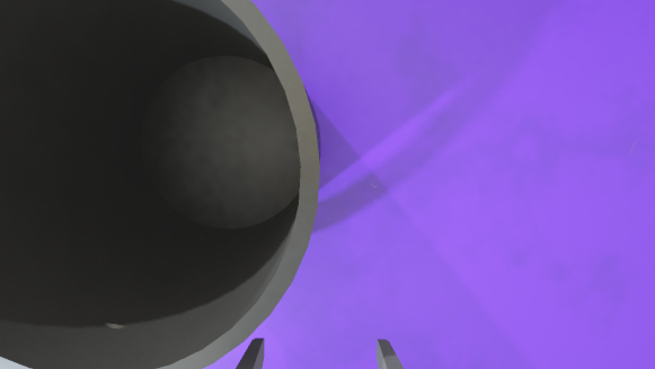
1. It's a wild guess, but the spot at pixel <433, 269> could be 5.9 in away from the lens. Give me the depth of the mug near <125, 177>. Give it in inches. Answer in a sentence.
Its depth is about 6 in.
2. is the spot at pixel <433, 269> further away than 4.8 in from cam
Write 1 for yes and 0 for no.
1
